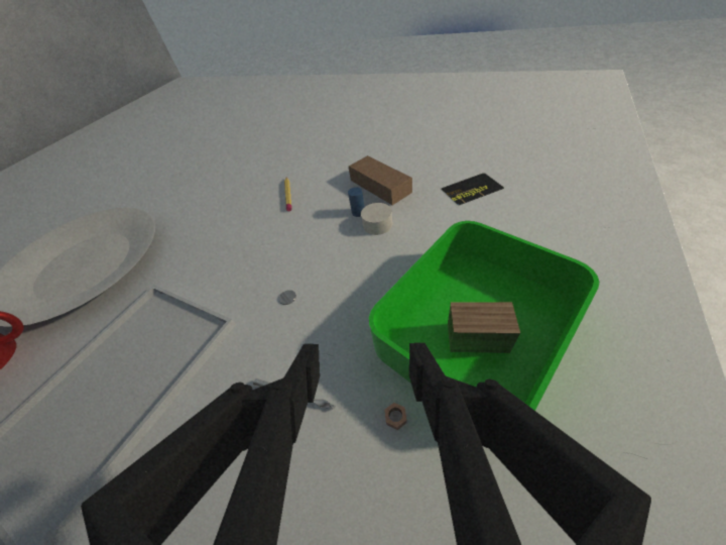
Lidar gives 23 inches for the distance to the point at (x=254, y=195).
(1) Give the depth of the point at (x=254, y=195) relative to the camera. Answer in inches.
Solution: 23 inches.
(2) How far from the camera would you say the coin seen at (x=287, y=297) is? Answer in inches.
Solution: ~16.1 inches.
